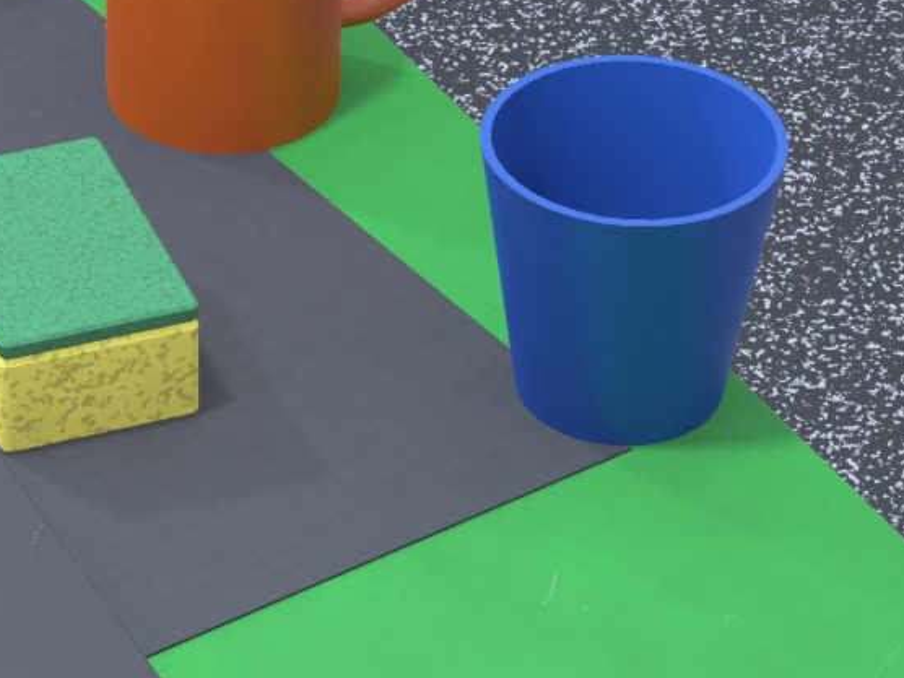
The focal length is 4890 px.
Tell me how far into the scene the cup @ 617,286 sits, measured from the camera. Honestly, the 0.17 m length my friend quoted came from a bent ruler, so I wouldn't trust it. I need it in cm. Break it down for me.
Actual span ~ 10.8 cm
Endpoints: (556, 429), (656, 57)
Span in pixels = sqrt((656 - 556)**2 + (429 - 57)**2) = 385 px
Distance = focal length * actual span / span in pixels = 4890 * 10.8 / 385 = 137.2 cm
